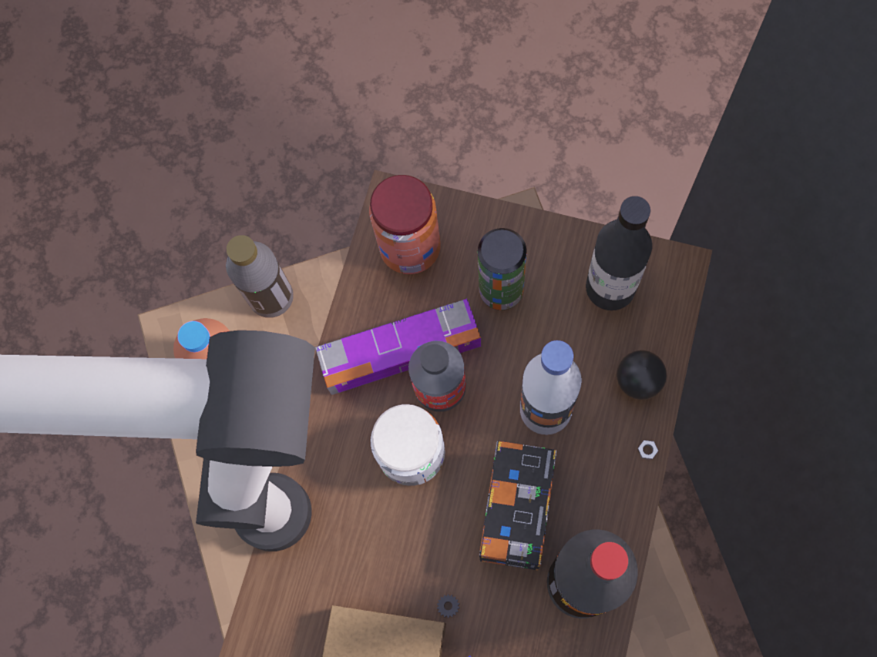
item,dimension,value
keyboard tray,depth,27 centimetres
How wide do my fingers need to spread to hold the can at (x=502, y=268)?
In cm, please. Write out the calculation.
Depth ≈ 114.1 cm
Edge pixels: (478, 269), (525, 269)
Size in the image = 525 − 478 = 47 px
Focal length ≈ 1060 px
True size = depth × size in the image / focal length = 114.1 × 47 / 1060 = 5.1 cm
